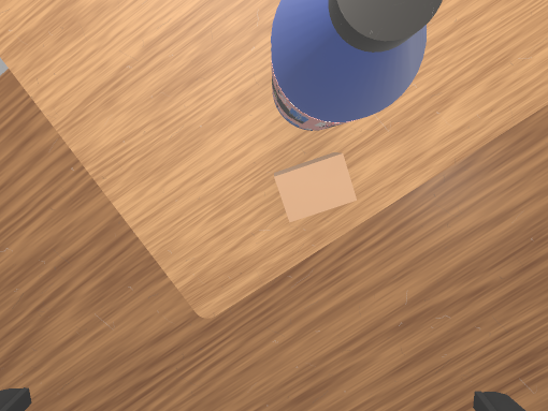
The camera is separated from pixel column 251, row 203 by 31 centimetres.
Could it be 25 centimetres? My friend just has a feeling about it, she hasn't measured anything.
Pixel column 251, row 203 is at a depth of 31 centimetres.
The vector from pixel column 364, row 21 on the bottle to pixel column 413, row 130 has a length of 21 centimetres.
